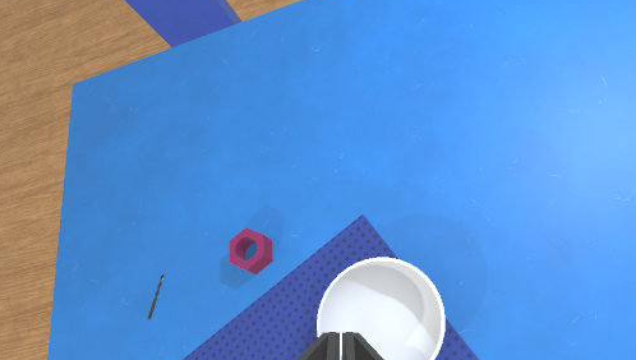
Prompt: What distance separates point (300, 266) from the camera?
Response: Close to 0.509 metres.

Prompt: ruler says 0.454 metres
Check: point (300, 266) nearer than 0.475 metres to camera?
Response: yes

